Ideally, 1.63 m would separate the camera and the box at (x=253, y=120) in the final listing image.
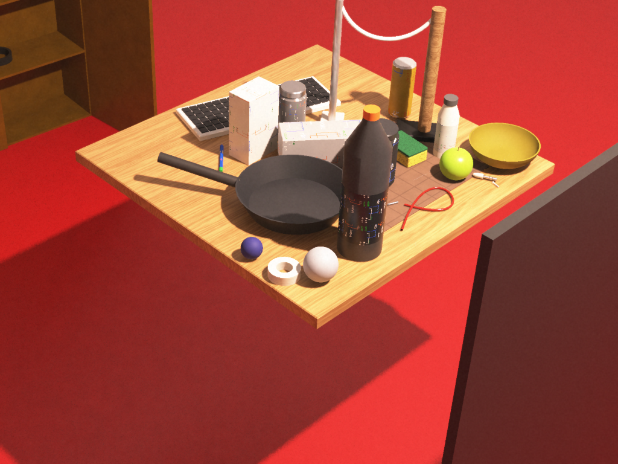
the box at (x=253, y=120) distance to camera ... 2.28 m
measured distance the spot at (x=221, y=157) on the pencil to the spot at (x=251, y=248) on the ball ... 0.35 m
